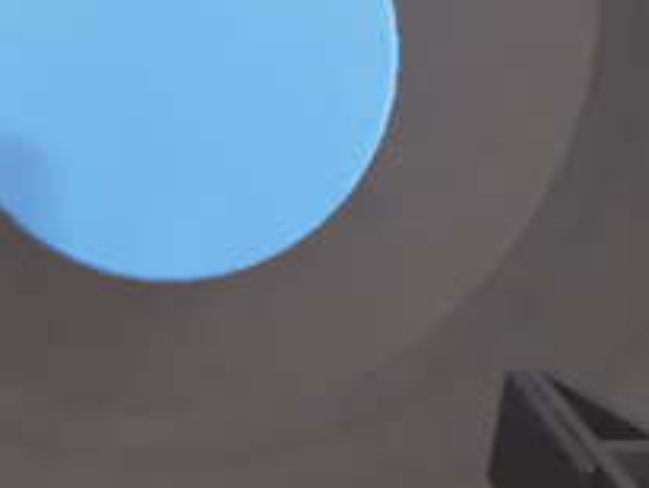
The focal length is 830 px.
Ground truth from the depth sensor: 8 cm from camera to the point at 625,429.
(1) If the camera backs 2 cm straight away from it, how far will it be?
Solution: 10 cm
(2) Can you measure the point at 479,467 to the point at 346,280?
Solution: 3.7 cm
